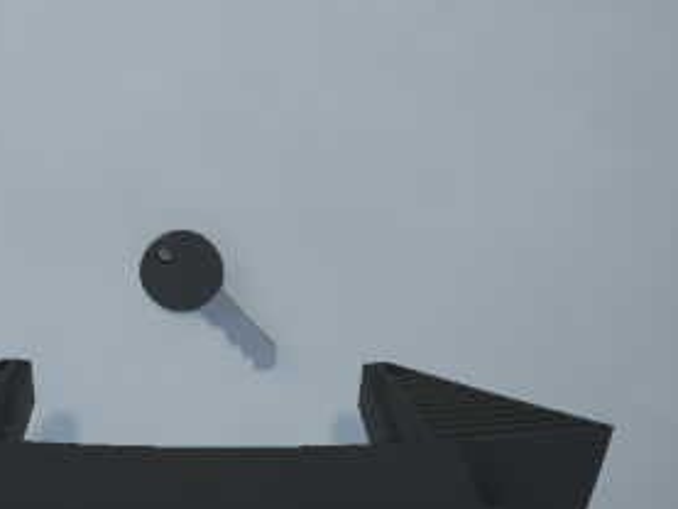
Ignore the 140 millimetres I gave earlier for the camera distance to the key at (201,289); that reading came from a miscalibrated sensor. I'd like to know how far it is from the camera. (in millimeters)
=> 197 millimetres
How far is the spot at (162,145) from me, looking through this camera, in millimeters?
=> 186 millimetres
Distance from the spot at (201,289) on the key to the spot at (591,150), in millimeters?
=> 109 millimetres
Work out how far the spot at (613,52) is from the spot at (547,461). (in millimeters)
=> 115 millimetres
